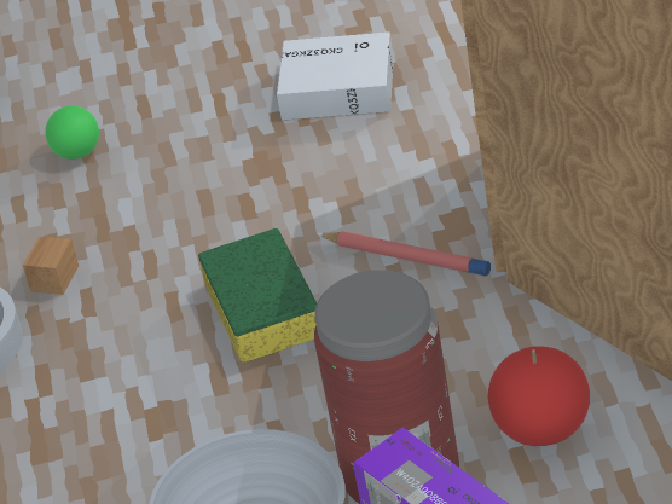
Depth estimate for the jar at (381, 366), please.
147 centimeters
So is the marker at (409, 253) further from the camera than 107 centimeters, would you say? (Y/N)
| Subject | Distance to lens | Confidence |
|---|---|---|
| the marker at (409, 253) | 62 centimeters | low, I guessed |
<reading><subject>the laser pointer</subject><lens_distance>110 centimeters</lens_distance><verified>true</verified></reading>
Y
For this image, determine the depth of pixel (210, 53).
198 centimeters
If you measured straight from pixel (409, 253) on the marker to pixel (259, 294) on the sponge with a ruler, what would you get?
12 centimeters
